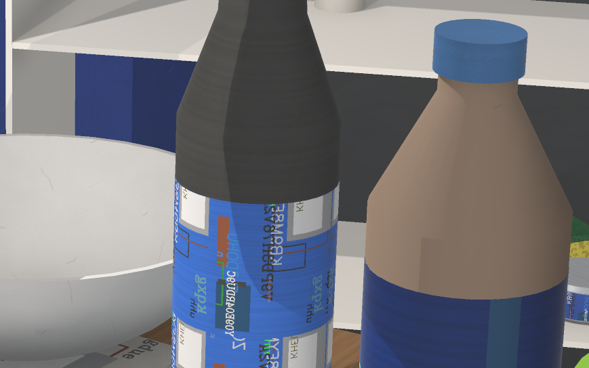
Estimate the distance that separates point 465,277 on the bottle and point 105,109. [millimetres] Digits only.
2352
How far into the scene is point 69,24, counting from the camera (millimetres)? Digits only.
2207
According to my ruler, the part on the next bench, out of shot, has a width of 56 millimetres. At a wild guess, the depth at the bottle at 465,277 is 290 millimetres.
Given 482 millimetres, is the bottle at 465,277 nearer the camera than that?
No
